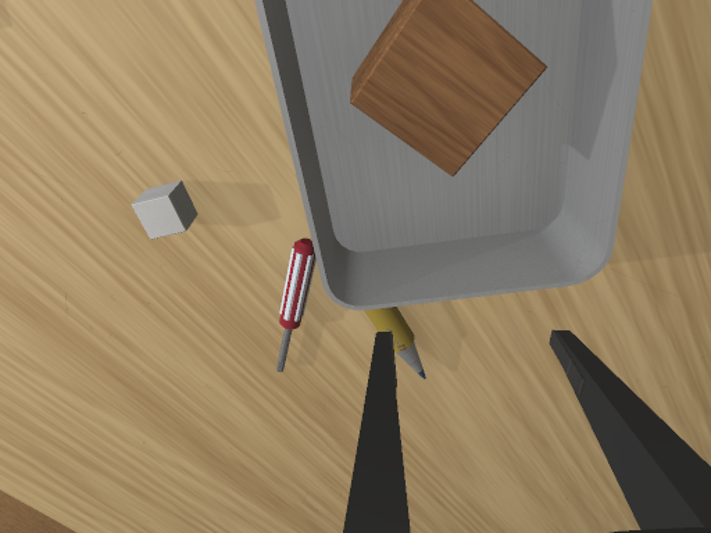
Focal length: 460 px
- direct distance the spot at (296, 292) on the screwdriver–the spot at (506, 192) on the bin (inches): 5
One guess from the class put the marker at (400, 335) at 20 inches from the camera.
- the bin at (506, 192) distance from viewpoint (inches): 10
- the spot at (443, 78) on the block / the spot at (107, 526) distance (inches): 19
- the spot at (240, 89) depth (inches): 9
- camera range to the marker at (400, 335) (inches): 11
